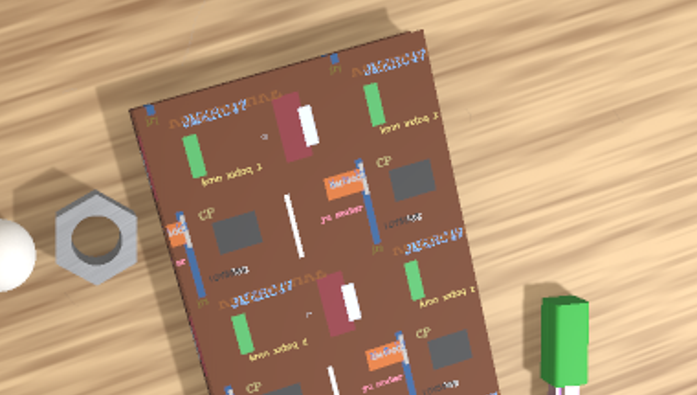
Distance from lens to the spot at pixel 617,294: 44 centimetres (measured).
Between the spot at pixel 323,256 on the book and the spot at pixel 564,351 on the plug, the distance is 12.3 centimetres.
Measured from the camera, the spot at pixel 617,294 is 44 centimetres away.
